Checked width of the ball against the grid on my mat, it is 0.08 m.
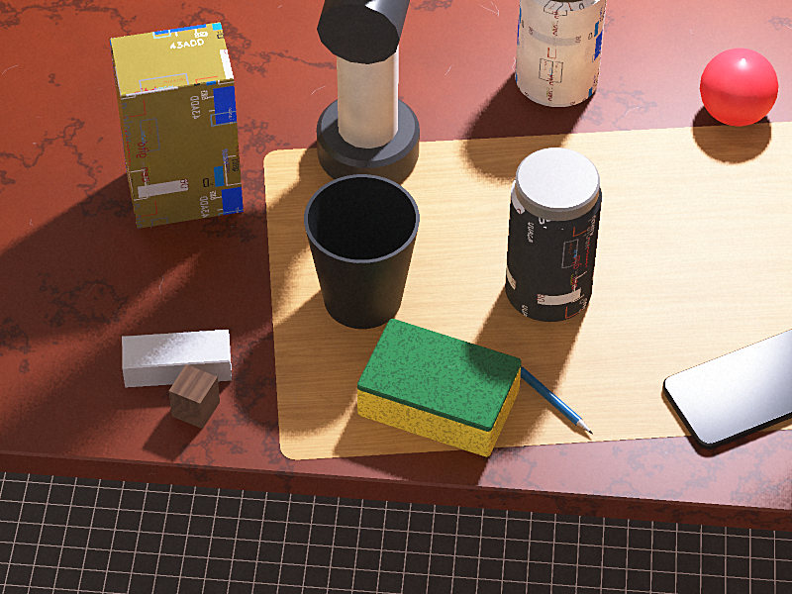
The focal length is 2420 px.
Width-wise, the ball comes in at 0.08 m.
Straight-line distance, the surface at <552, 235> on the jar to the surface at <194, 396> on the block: 0.37 m.
